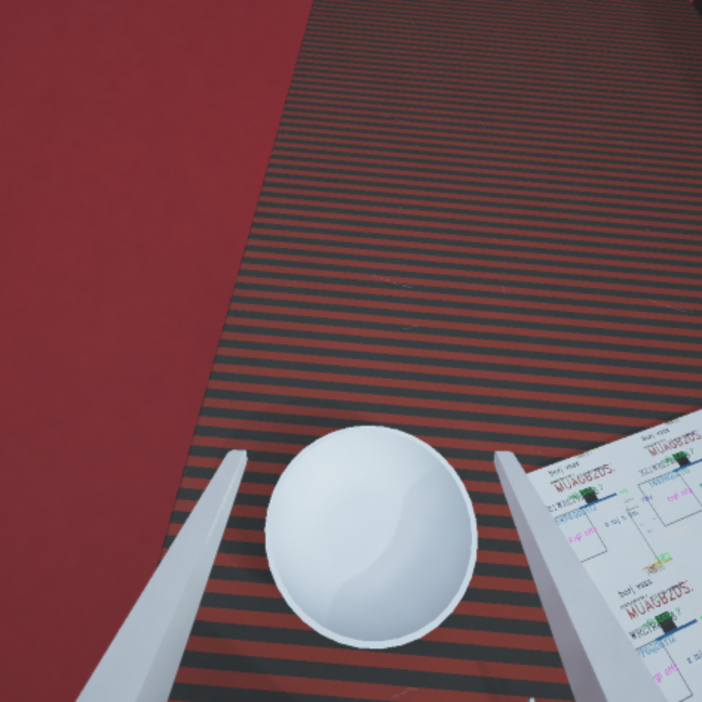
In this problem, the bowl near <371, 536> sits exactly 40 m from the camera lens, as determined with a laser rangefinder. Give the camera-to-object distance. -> That 40 m doesn't fit this picture. I'd estimate 0.28 m.
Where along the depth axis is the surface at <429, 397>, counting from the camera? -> approximately 0.34 m
